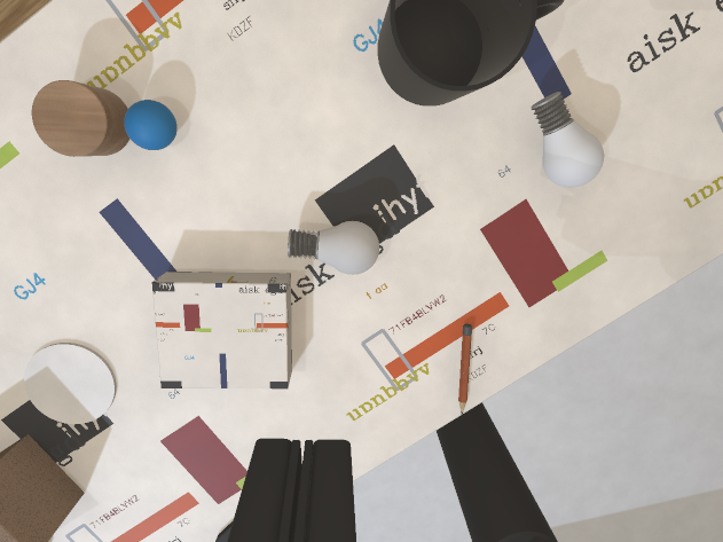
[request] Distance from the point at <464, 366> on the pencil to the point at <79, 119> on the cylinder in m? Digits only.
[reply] 0.392
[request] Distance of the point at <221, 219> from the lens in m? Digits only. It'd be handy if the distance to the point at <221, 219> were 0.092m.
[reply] 0.435
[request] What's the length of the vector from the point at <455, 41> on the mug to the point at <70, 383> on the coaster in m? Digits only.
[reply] 0.473
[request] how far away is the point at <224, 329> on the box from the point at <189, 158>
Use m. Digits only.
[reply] 0.153
